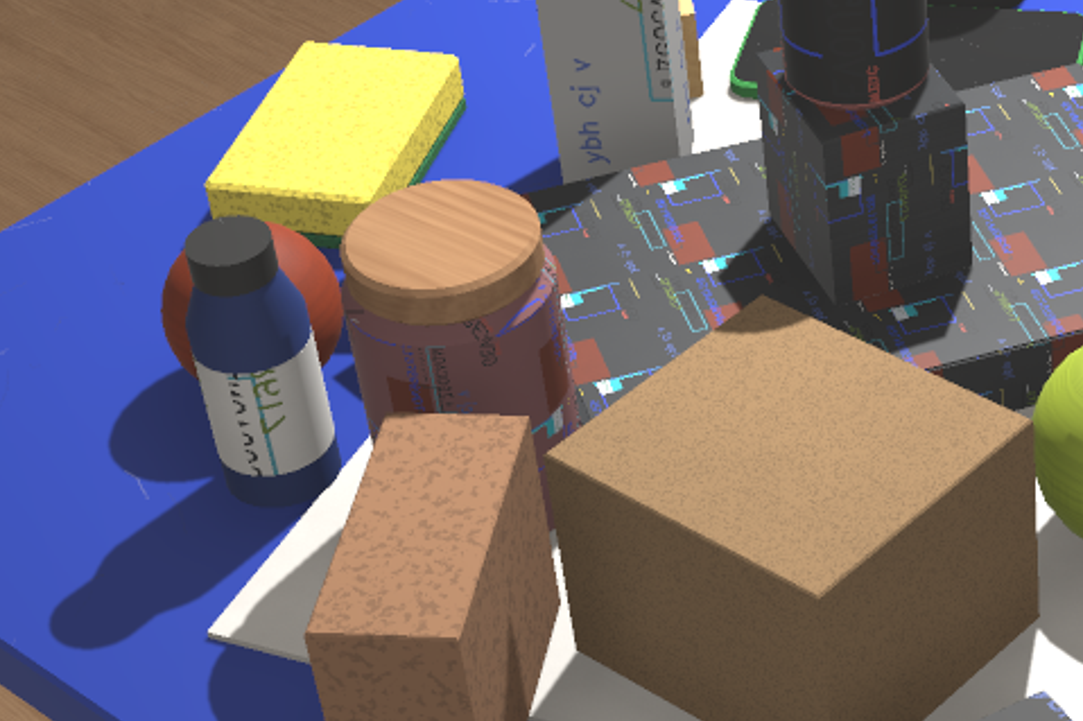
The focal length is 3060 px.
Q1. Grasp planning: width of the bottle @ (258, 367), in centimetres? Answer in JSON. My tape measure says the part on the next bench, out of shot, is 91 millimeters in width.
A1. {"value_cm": 4.1}

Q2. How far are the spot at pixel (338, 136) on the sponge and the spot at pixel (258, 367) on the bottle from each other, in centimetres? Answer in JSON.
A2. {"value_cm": 20.7}

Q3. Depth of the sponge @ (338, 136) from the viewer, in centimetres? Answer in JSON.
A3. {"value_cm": 124.1}

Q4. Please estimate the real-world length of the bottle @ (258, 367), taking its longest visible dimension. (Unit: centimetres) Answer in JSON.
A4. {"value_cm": 10.9}

